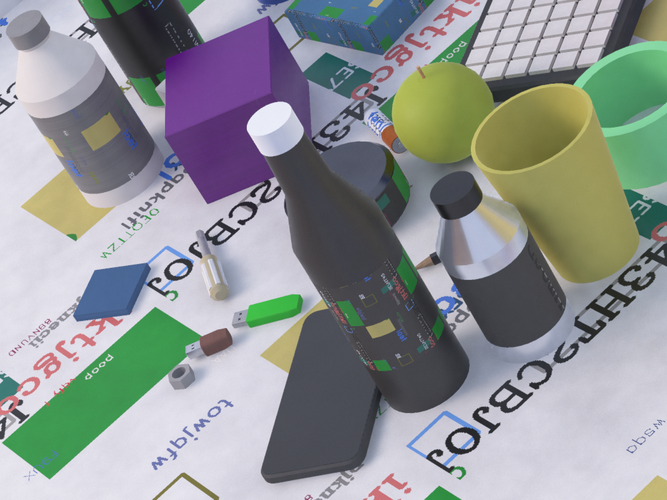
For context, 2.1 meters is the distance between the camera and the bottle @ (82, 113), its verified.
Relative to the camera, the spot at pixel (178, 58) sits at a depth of 2.13 meters.
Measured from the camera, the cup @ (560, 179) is 1.78 meters away.
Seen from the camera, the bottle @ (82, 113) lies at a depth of 2.1 meters.
